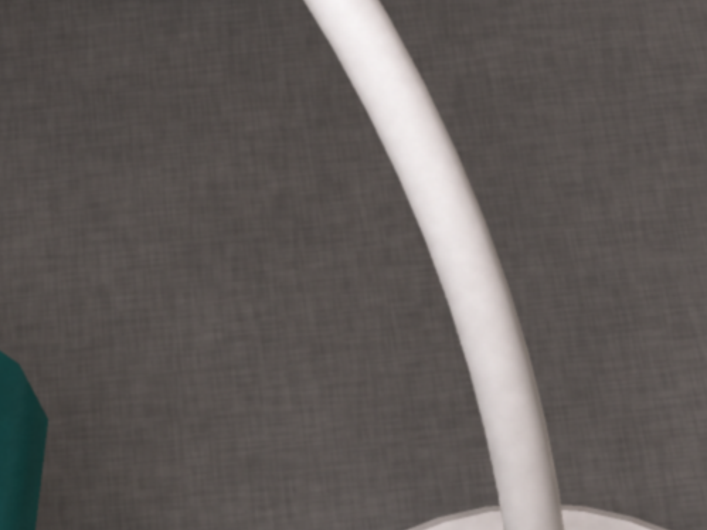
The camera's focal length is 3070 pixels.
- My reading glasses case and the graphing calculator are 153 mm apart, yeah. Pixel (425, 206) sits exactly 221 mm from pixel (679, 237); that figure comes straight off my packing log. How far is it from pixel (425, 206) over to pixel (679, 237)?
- 221 mm.
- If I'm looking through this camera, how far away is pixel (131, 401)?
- 730 mm.
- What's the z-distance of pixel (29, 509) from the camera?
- 574 mm.
